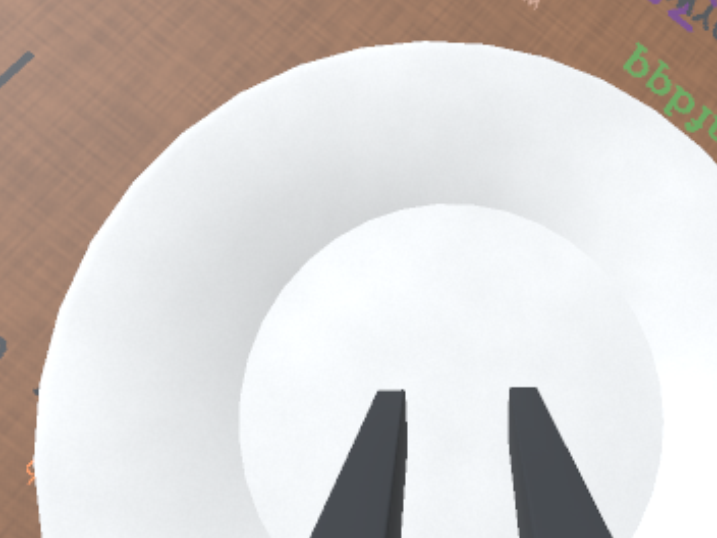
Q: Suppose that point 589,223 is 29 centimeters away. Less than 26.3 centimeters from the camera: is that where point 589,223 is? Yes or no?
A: no
